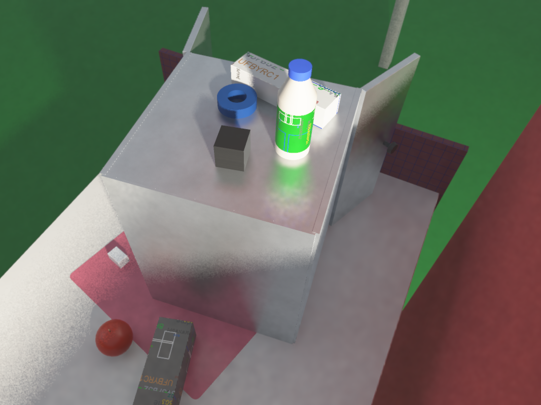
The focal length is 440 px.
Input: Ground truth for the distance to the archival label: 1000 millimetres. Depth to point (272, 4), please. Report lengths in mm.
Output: Approx. 3336 millimetres.
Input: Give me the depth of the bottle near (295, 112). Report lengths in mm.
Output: Approx. 600 millimetres.
